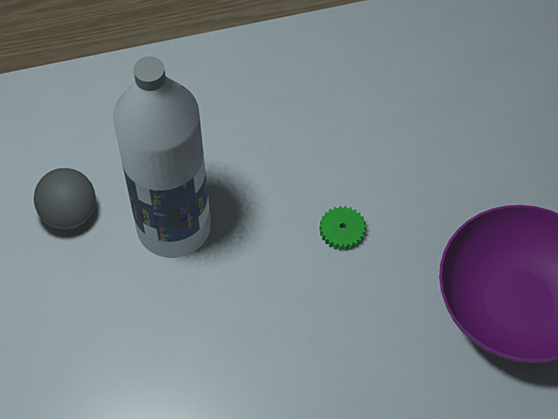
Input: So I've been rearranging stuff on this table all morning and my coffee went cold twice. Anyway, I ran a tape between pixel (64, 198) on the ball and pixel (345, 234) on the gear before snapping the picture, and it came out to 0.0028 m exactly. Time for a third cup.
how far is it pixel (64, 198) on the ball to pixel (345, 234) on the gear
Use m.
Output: 0.0028 m can't be right. It looks like about 0.33 m.
